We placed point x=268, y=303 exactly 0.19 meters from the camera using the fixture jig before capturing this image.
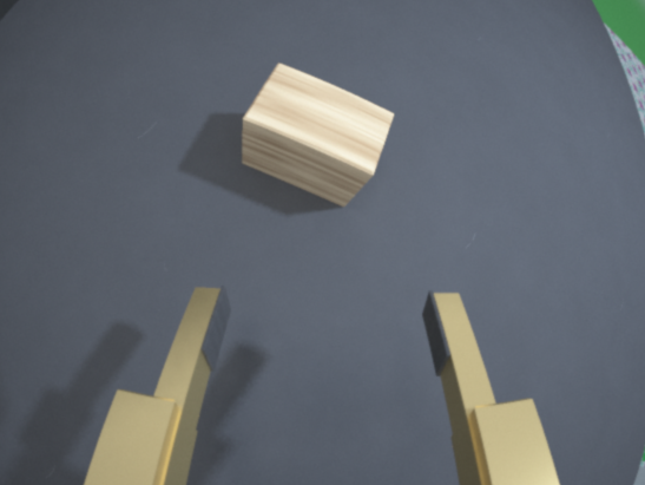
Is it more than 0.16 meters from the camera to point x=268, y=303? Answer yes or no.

Yes

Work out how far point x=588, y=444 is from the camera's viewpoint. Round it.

About 0.22 meters

